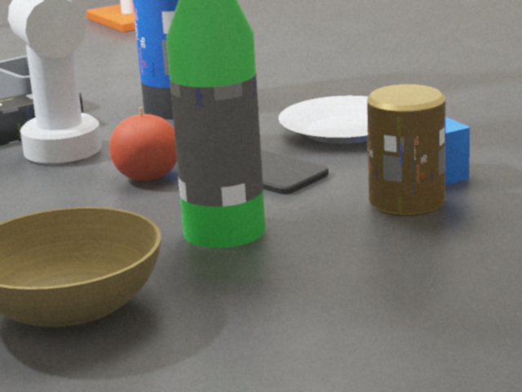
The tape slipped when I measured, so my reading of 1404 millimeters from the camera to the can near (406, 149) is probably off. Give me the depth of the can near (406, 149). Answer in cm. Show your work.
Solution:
True size ≈ 7.2 cm
Opposite edges: (368, 150), (444, 150)
Size in pixels = 444 − 368 = 76 px
Focal length ≈ 1160 px
Distance = focal length × true size / size in pixels = 1160 × 7.2 / 76 = 109.9 cm
